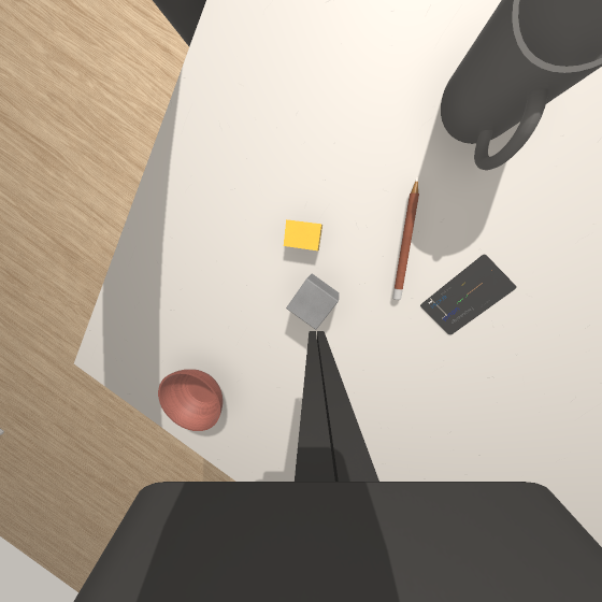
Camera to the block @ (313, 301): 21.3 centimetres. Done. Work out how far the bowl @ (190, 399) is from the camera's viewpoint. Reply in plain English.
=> That's 31.2 centimetres.
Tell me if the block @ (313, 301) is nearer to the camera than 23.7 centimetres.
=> yes
